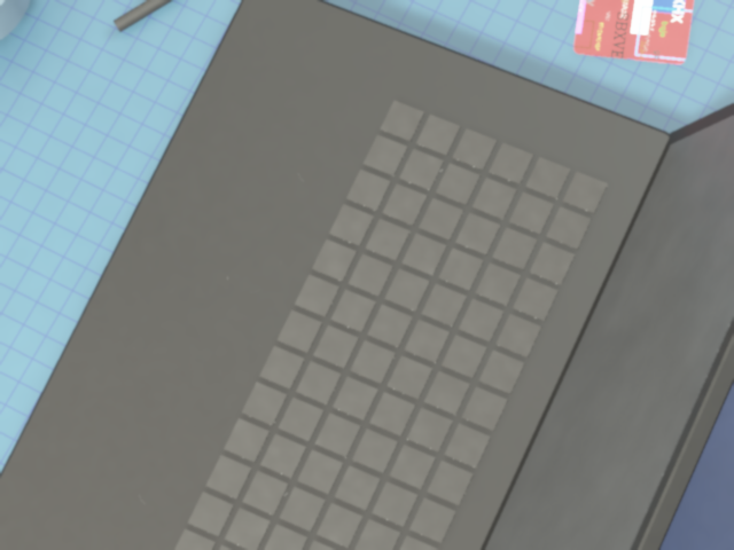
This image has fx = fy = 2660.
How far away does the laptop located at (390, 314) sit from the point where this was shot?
~4.1 ft
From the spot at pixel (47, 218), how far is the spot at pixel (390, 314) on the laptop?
~0.6 ft
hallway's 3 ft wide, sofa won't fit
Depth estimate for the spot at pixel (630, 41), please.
~4.2 ft
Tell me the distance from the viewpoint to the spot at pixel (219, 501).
~4 ft
